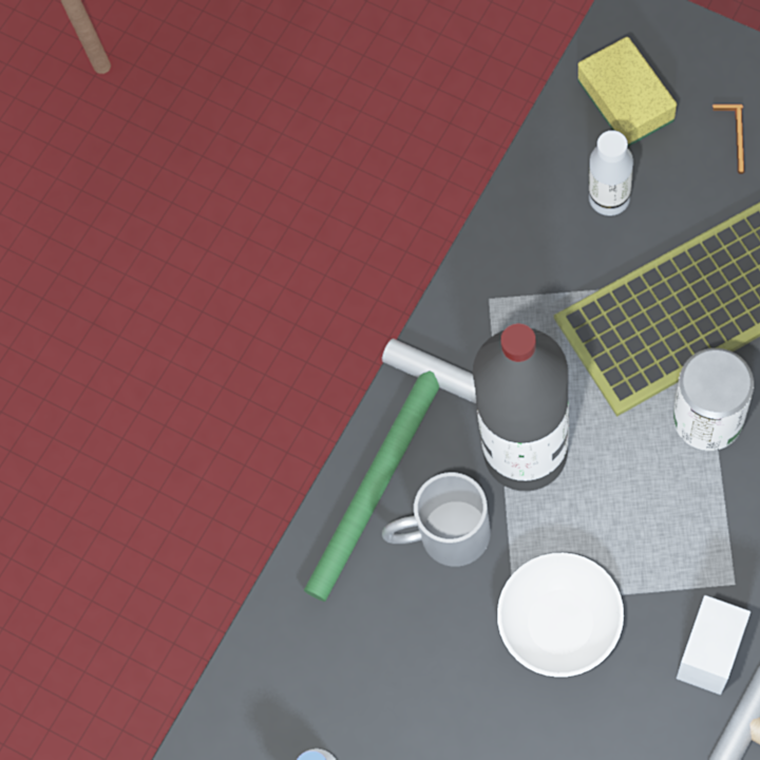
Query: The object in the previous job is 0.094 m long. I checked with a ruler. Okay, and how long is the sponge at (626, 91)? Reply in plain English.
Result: It comes to about 0.11 m.
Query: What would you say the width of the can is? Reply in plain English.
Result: 0.07 m
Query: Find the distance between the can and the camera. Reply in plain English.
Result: Its depth is about 1.72 m.
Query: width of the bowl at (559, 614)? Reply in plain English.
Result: Looks like 0.12 m.
